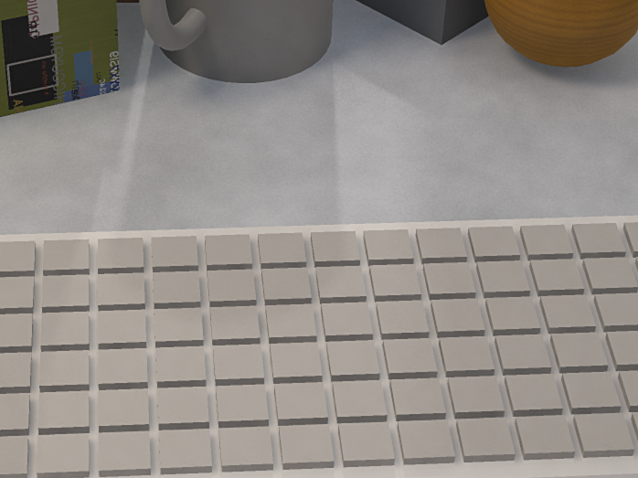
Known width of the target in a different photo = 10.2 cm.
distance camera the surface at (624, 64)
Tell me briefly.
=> 76.3 cm or so.
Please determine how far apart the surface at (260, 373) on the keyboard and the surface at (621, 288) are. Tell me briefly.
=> Around 13.3 cm.
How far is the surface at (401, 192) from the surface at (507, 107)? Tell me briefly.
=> ~7.3 cm
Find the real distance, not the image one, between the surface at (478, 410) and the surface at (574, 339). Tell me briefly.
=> About 4.9 cm.
